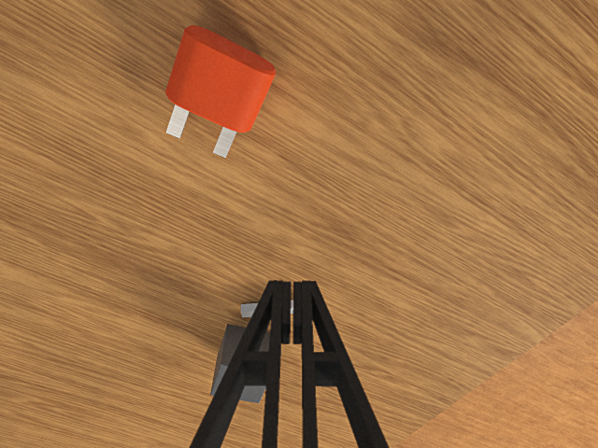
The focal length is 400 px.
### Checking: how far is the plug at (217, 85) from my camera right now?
~15.9 cm

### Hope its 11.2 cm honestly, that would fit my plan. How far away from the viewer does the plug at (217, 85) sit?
~15.9 cm

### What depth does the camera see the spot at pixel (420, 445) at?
~164.5 cm

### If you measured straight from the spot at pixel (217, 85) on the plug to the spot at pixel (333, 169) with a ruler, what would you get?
~7.4 cm

